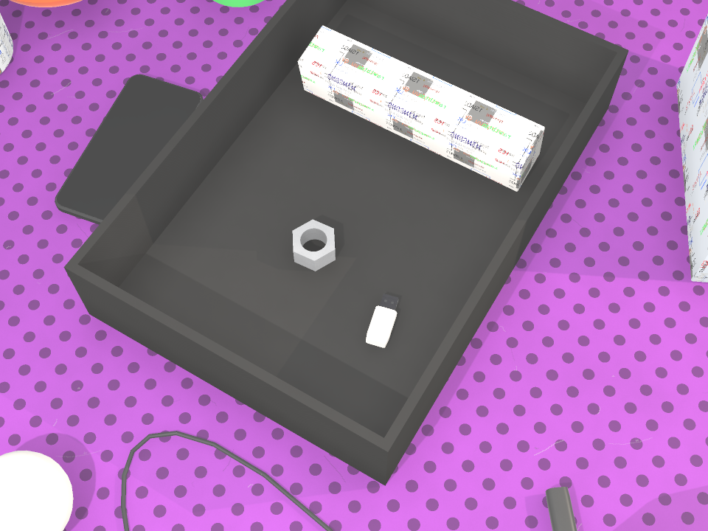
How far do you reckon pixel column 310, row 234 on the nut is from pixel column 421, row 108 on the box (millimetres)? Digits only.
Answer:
134
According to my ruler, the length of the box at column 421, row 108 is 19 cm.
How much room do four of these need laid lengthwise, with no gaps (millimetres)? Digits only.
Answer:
760
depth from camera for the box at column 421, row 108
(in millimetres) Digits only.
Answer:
729
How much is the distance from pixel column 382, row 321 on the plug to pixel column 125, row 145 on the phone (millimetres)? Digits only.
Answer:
243
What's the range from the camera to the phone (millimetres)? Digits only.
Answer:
758
